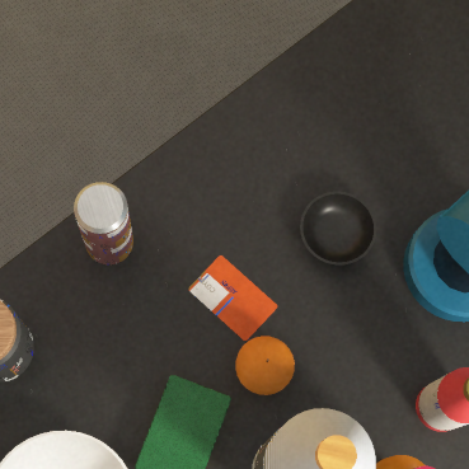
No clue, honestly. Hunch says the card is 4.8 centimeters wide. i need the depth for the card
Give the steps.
Actual size ≈ 5.4 cm
Edge pixels: (216, 315), (249, 280)
Size in pixels = sqrt((249 - 216)^2 + (315 - 280)^2) = 48 px
Focal length ≈ 1030 px
Distance = focal length * actual size / size in pixels = 1030 * 5.4 / 48 = 115.9 cm
